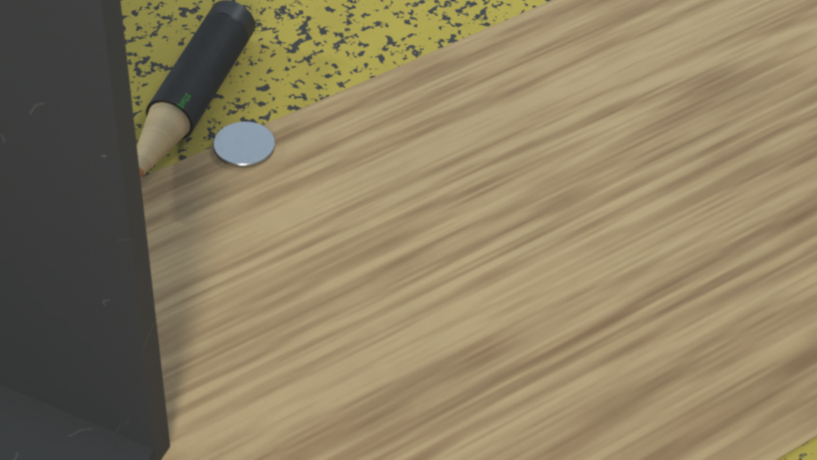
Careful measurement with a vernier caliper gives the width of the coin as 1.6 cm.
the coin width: 1.6 cm
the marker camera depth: 45.6 cm
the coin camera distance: 45.6 cm
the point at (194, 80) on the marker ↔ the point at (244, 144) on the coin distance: 2.1 cm
